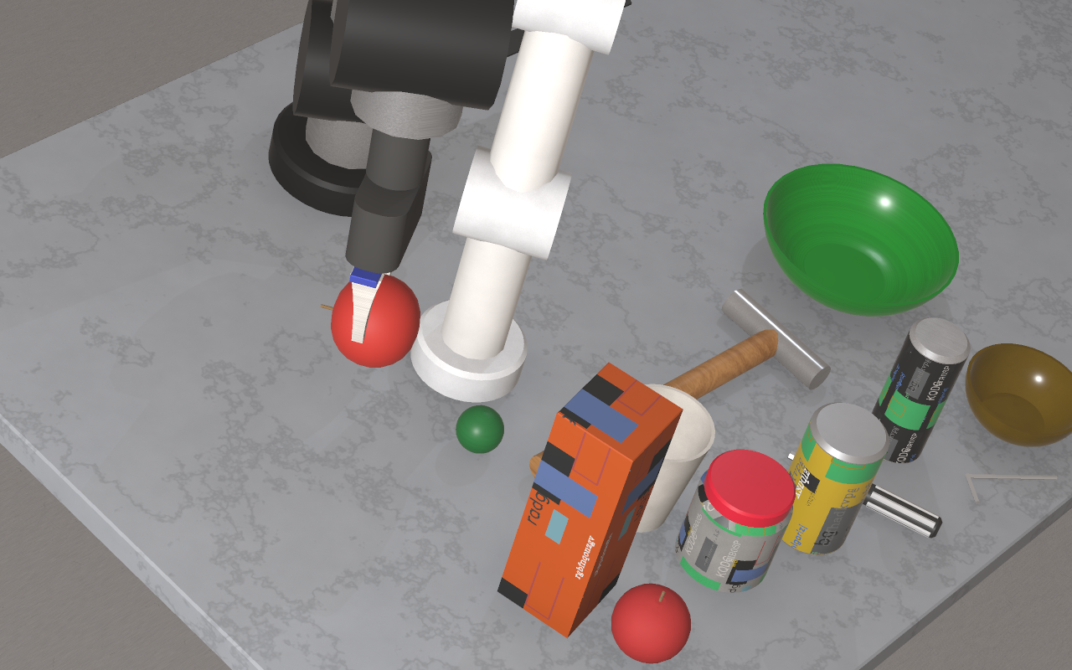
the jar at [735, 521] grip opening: 0.08 metres
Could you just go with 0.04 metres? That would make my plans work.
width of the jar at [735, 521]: 0.08 metres
